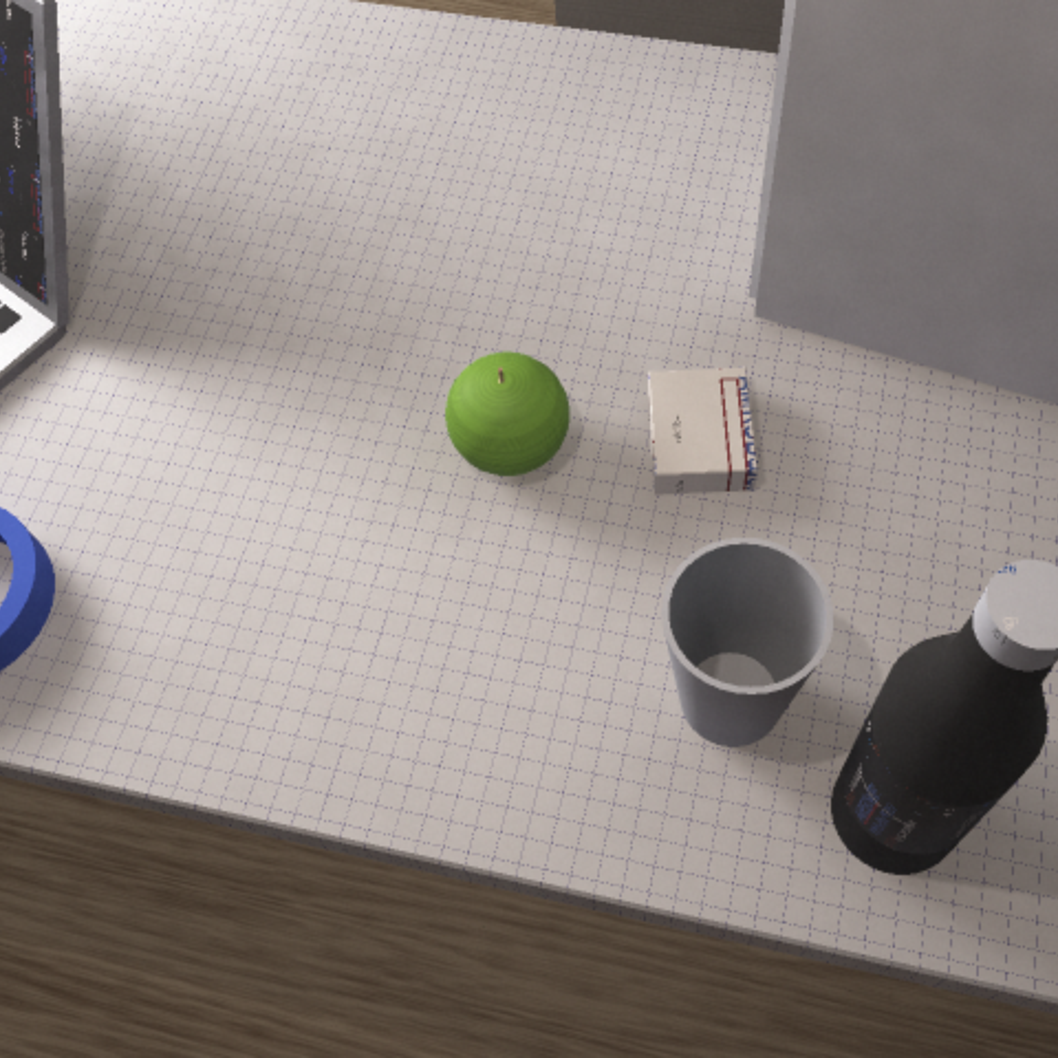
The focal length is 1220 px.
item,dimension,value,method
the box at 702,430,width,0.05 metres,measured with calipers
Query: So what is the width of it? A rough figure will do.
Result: 0.05 metres
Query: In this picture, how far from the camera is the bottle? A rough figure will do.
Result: Around 0.39 metres
